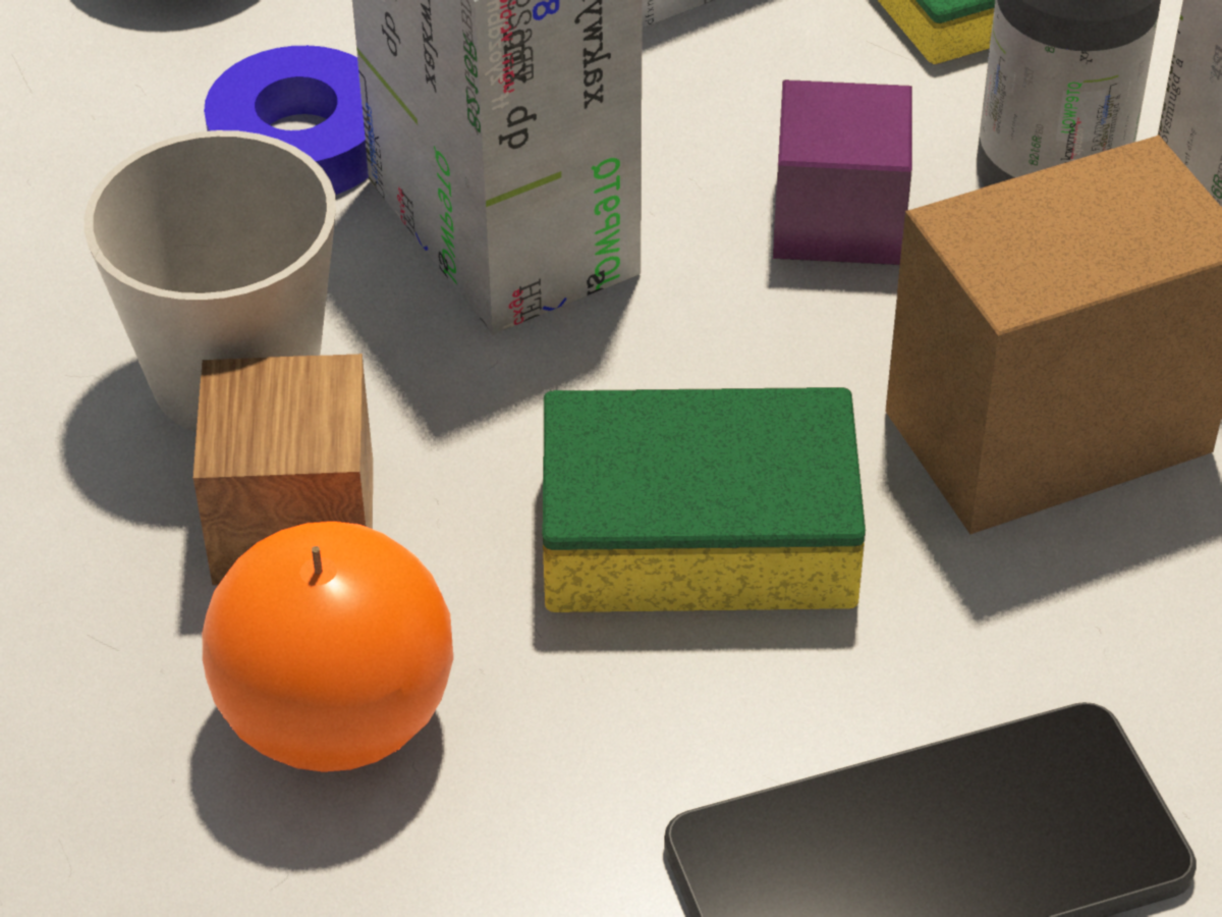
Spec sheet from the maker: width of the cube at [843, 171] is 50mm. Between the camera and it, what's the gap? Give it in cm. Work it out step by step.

Actual span = 5.0 cm, as given
Endpoints: (777, 168), (910, 175)
Span in the image = sqrt((910 - 777)**2 + (175 - 168)**2) = 133 px
Focal length ~ 2680 px
Depth = focal length * actual span / span in the image = 2680 * 5.0 / 133 = 100.8 cm
